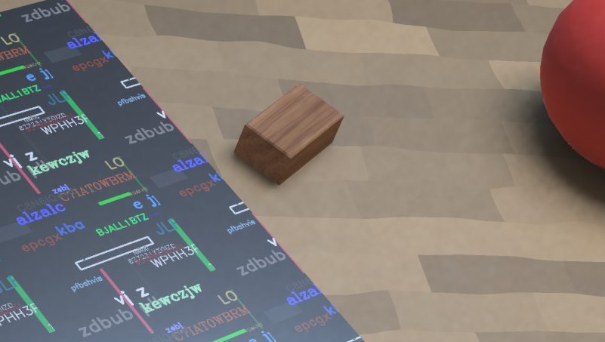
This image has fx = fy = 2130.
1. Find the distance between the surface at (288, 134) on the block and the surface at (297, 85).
roughly 28 mm
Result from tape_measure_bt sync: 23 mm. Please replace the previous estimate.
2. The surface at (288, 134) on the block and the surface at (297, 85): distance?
23 mm
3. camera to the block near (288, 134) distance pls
roughly 628 mm
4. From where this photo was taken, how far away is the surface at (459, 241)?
roughly 637 mm
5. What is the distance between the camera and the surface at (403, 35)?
roughly 700 mm
